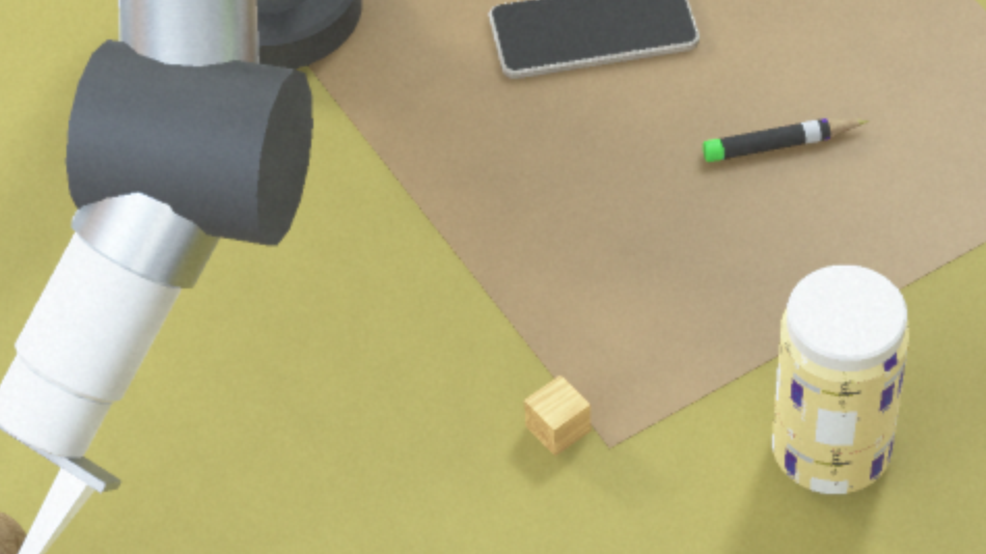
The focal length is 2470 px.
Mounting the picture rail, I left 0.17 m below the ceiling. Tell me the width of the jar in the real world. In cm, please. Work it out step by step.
Depth ≈ 145.1 cm
Endpoints: (779, 374), (901, 384)
Span in pixels = √((901 - 779)² + (384 - 374)²) = 122 px
Physical span = depth × span in pixels / focal length = 145.1 × 122 / 2470 = 7.2 cm
